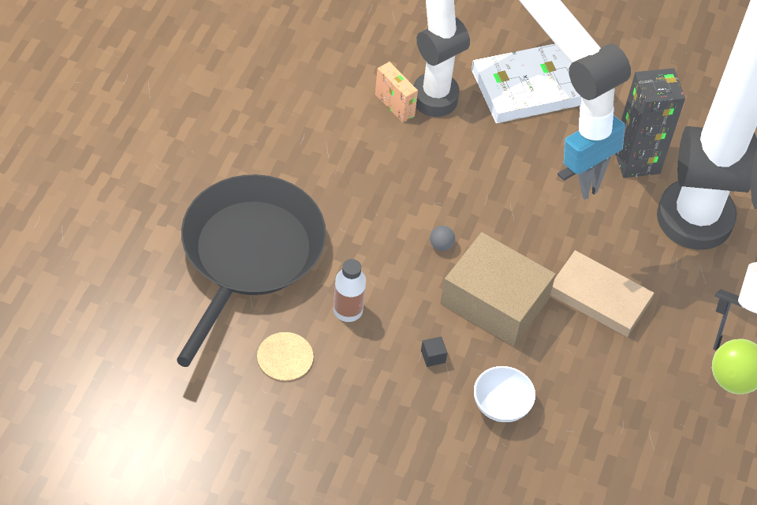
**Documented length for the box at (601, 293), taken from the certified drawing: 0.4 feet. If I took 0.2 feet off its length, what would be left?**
That would be 0.2 feet.

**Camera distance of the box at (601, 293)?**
The camera is 7.2 feet from the box at (601, 293).

